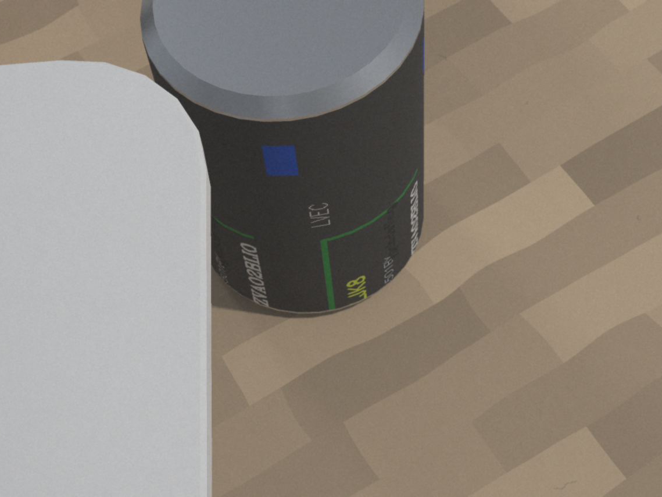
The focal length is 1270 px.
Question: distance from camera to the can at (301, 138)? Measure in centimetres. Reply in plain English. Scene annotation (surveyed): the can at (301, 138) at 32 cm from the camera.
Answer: The camera is 32 cm from the can at (301, 138).

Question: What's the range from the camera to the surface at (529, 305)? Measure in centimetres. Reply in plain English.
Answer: That's 40.1 cm.

